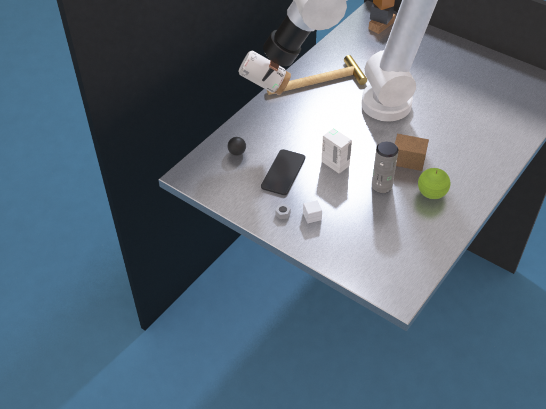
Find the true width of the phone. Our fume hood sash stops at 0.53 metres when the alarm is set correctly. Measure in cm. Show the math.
Depth ≈ 190.4 cm
Edge pixels: (271, 166), (295, 178)
Size in the image = √((295 - 271)² + (178 - 166)²) = 27 px
Focal length ≈ 750 px
Actual size = depth × size in the image / focal length = 190.4 × 27 / 750 = 6.9 cm
